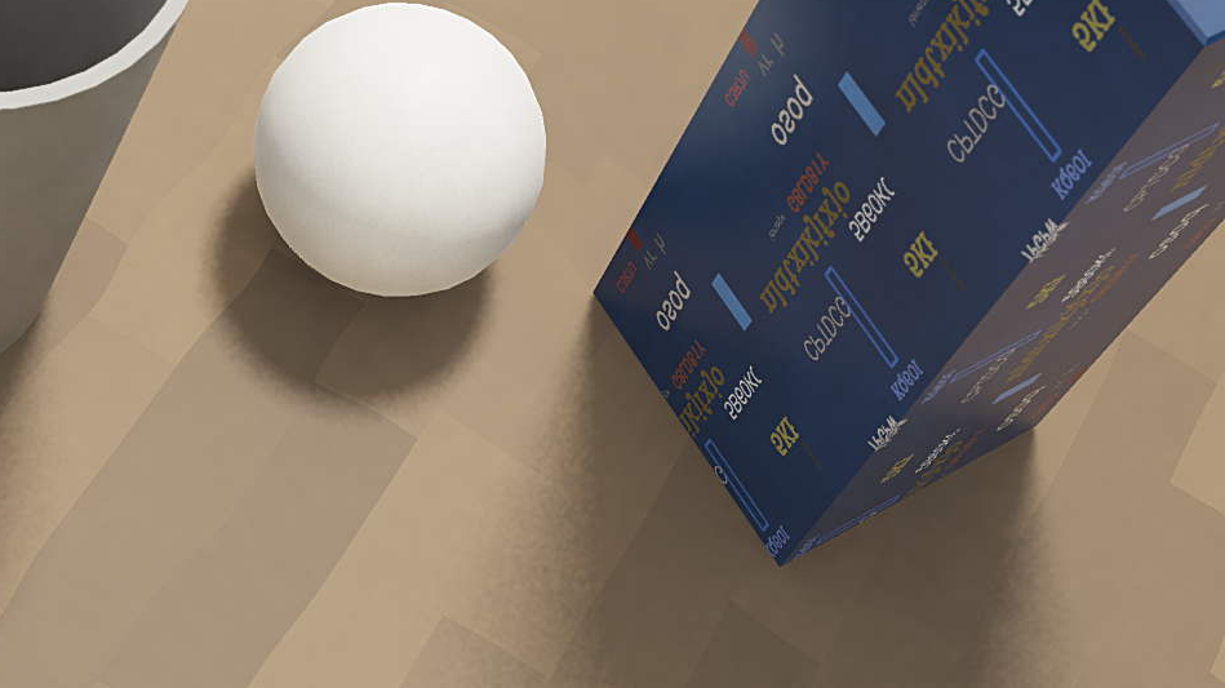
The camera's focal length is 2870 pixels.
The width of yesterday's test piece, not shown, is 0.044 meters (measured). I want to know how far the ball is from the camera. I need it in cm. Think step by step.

Real size: about 5.5 cm
Endpoints: (253, 149), (545, 149)
Apparent size = 545 - 253 = 292 px
Depth = focal length * real size / apparent size = 2870 * 5.5 / 292 = 54.1 cm
